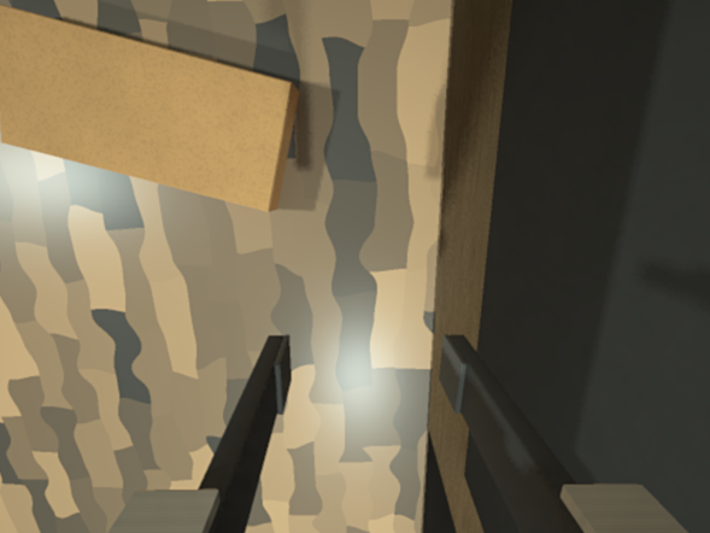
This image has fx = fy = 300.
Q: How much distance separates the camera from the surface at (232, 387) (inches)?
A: About 10.1 inches.
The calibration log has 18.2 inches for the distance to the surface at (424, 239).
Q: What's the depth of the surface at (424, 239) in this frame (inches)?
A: 18.2 inches.
